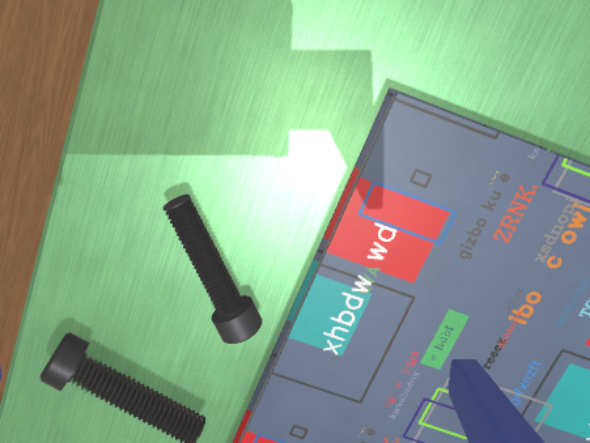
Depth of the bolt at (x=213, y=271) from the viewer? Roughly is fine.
About 0.19 metres

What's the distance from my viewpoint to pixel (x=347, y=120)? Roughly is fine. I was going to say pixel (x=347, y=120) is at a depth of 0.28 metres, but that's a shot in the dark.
About 0.19 metres

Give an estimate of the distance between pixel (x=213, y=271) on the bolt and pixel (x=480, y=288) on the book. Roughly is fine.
About 0.09 metres

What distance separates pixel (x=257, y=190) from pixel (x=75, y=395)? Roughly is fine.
About 0.11 metres

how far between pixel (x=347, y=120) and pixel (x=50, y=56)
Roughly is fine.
About 0.8 metres

